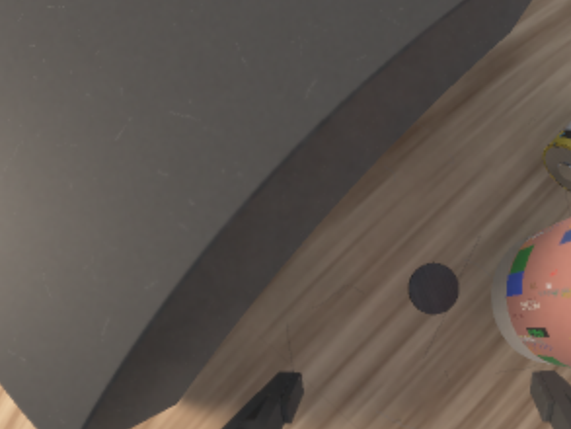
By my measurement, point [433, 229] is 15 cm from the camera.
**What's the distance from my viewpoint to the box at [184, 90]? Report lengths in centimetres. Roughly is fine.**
9 cm

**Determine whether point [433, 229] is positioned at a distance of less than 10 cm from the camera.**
nope

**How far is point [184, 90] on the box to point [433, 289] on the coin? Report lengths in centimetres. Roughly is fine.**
10 cm

